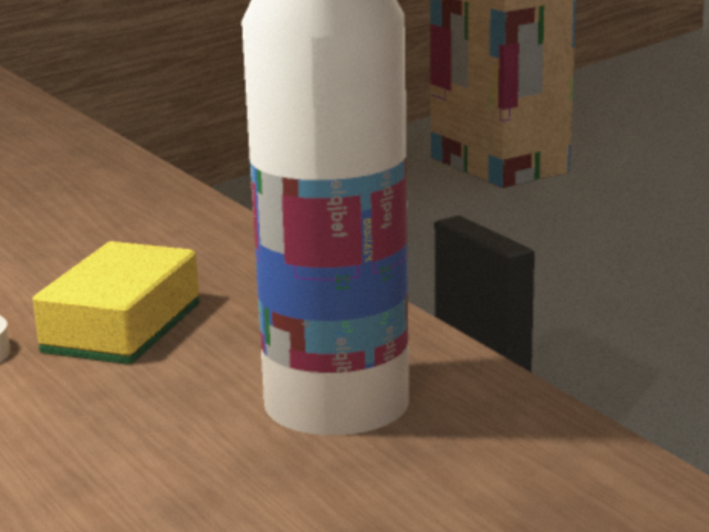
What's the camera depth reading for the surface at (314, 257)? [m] 0.804 meters
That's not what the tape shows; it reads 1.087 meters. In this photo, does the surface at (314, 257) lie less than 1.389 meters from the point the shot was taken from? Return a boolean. true
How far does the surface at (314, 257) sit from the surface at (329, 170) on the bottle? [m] 0.069 meters
